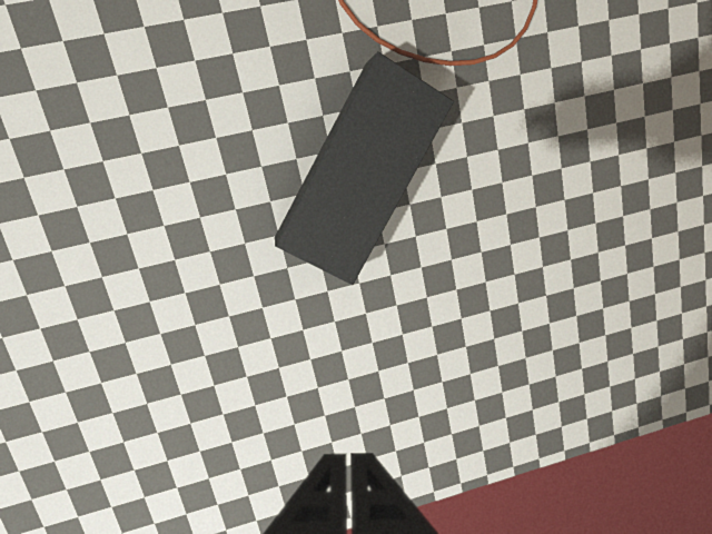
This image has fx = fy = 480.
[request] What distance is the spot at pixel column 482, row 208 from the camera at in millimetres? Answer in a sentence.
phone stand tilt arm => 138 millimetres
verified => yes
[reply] Along the camera's viewing axis, the spot at pixel column 482, row 208 is 364 millimetres out.
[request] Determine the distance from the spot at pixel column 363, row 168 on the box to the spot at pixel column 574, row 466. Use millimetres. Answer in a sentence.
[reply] In the real scene, the spot at pixel column 363, row 168 on the box and the spot at pixel column 574, row 466 are separated by 1373 millimetres, point to point.
